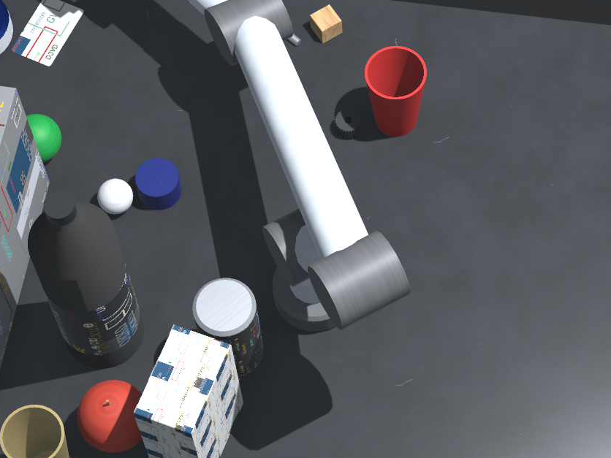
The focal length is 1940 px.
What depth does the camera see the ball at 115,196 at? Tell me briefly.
Somewhere near 2.16 m.
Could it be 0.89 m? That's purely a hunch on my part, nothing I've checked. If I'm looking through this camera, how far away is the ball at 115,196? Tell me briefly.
Depth: 2.16 m.
